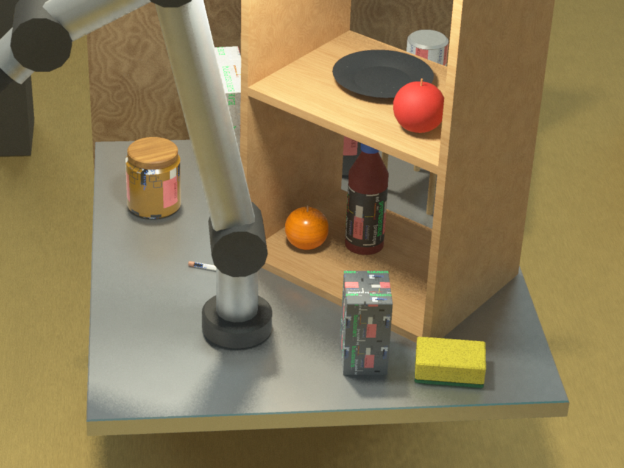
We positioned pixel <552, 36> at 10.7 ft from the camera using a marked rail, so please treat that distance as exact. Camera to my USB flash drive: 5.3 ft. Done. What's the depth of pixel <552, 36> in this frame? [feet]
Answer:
10.7 ft
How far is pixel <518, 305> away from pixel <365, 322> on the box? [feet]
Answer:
0.8 ft
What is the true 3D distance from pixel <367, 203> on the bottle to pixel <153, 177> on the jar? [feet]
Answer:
0.9 ft
